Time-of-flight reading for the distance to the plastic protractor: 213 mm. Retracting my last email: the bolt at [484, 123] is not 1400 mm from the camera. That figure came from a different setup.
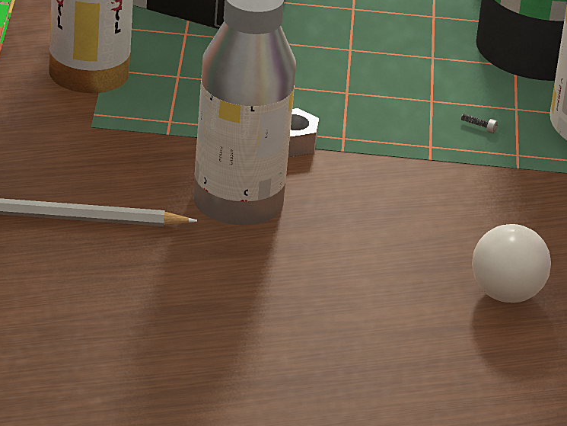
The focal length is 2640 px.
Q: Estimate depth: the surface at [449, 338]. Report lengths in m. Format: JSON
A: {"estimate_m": 1.31}
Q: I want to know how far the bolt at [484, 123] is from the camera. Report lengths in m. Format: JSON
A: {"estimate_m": 1.47}
